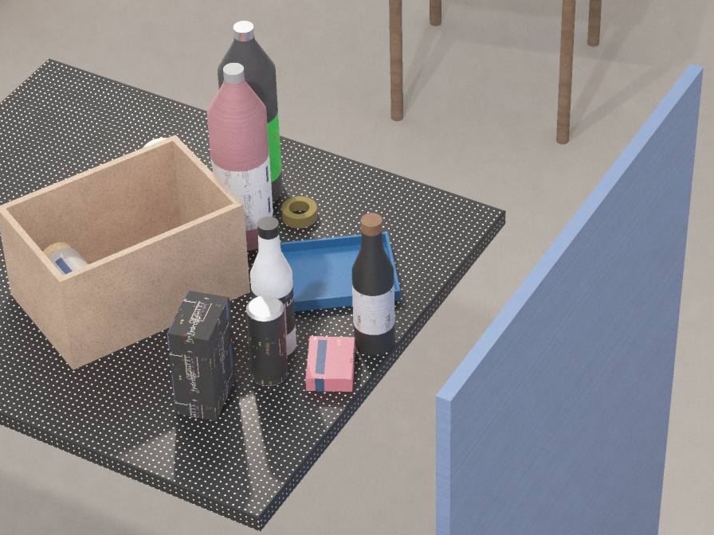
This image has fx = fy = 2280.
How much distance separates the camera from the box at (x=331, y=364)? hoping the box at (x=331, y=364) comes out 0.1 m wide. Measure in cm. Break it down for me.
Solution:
True size: about 6.7 cm
Edges: (306, 363), (353, 364)
Apparent size = sqrt((353 - 306)^2 + (364 - 363)^2) = 47 px
Depth = focal length * true size / apparent size = 2280 * 6.7 / 47 = 325.0 cm
